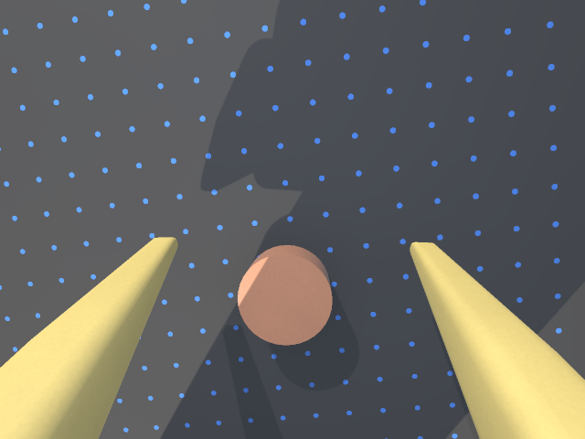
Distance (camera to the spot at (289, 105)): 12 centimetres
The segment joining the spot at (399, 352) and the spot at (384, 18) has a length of 13 centimetres.
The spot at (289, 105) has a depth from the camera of 12 centimetres.
